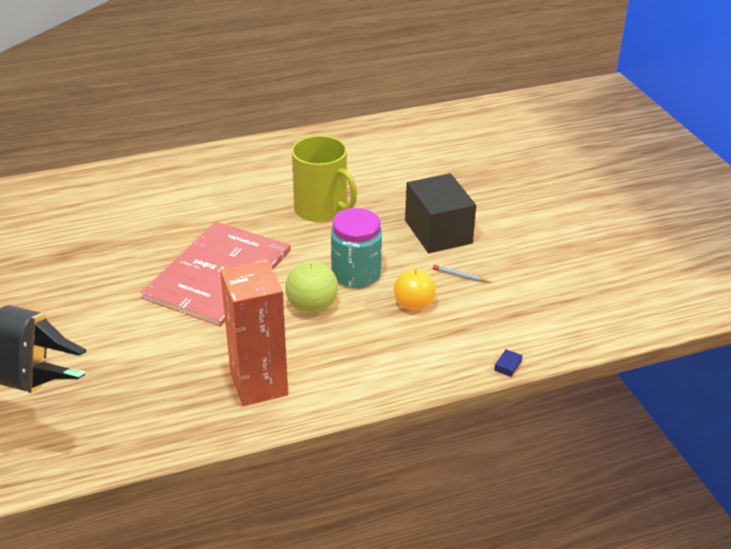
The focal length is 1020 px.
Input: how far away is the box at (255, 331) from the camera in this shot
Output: 1.29 meters
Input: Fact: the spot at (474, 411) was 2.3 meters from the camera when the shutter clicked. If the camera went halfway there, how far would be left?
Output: 1.15 meters
